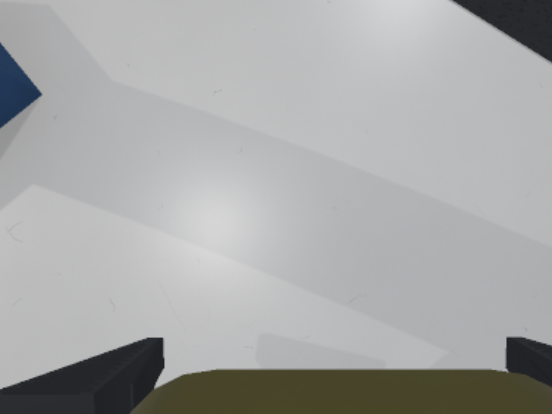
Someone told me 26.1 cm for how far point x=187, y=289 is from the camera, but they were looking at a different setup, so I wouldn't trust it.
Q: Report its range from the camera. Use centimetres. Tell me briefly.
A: 20.2 cm.
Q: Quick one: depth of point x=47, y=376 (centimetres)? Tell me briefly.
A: Depth: 12.2 cm.
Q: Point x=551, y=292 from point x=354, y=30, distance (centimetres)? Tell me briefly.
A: Looks like 12.3 cm.
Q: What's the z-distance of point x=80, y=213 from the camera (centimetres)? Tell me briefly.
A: 20.5 cm from the camera.
